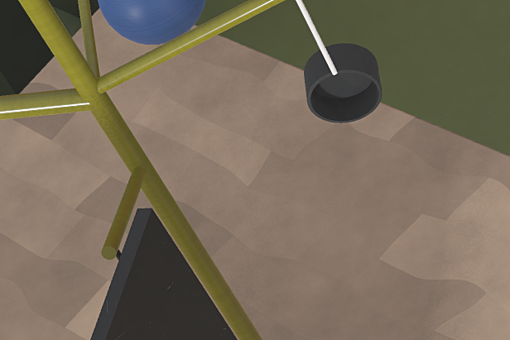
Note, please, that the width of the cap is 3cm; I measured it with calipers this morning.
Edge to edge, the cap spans 3cm.
